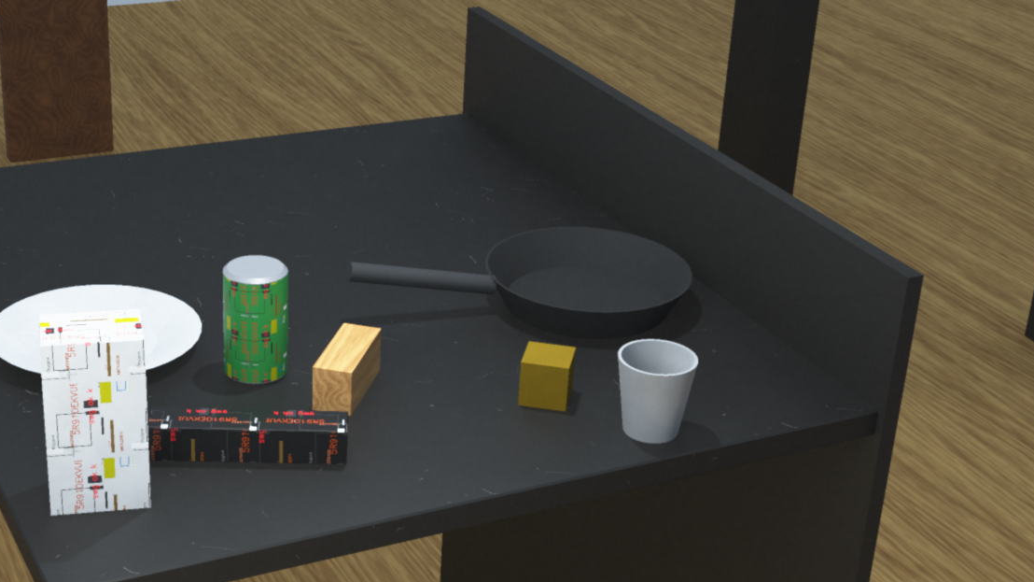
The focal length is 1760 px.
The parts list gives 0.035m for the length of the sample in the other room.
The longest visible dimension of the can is 0.13m.
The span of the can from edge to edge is 0.06m.
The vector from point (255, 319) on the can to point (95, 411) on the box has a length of 0.28m.
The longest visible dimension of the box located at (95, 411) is 0.18m.
